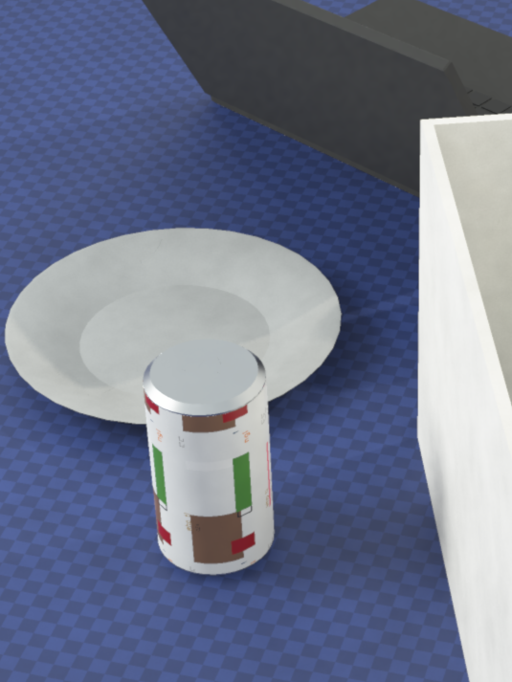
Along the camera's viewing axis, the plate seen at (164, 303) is 52 inches out.
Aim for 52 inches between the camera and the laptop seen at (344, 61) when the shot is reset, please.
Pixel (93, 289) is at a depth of 52 inches.
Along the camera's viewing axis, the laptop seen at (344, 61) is 51 inches out.
